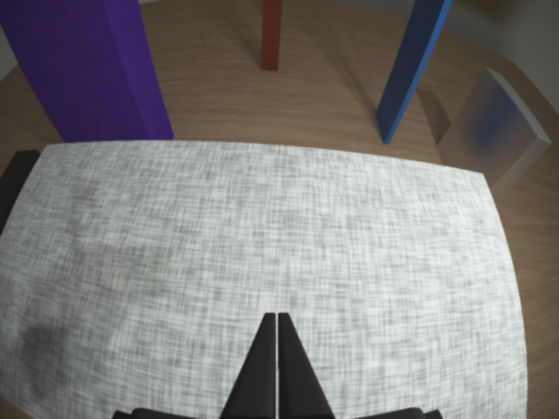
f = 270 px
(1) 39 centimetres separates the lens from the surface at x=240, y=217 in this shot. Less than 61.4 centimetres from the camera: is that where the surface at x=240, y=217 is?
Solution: Yes.
